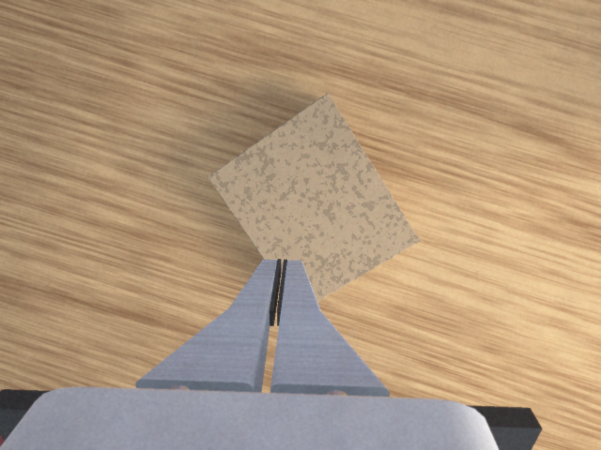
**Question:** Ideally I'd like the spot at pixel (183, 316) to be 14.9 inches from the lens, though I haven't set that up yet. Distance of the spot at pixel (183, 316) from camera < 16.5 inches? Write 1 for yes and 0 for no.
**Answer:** 1

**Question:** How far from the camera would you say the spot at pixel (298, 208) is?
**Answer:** 9.4 inches

